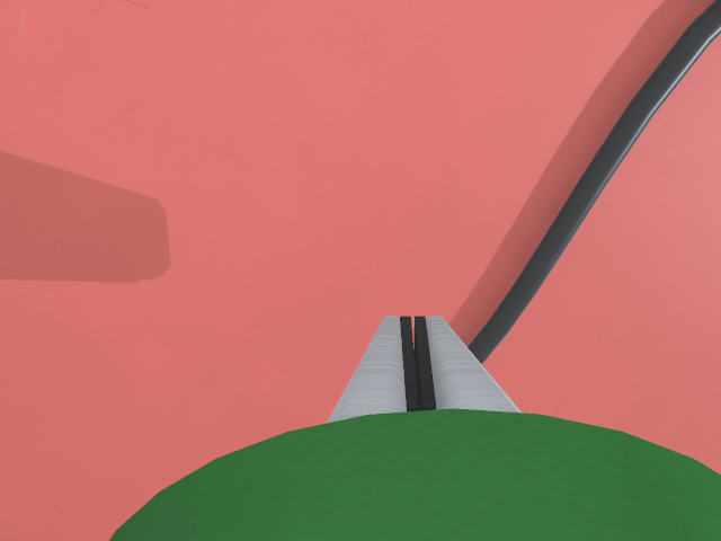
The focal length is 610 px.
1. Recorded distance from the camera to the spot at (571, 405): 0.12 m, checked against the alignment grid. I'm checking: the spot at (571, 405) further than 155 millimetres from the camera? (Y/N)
N.
